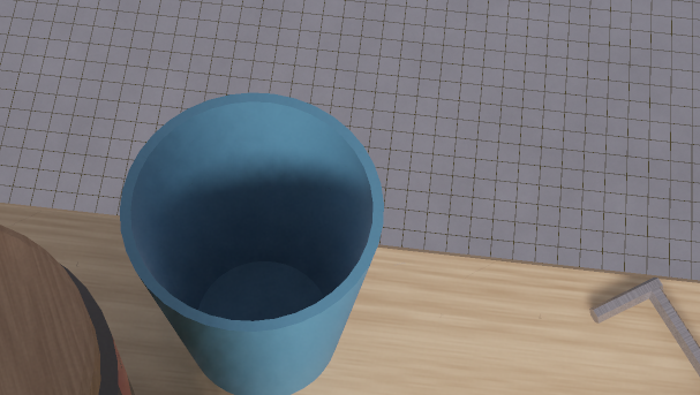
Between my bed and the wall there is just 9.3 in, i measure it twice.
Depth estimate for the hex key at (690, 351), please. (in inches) 18.1
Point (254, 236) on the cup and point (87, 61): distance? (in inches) 41.4
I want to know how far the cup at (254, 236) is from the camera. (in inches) 18
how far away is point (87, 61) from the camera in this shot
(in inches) 57.8
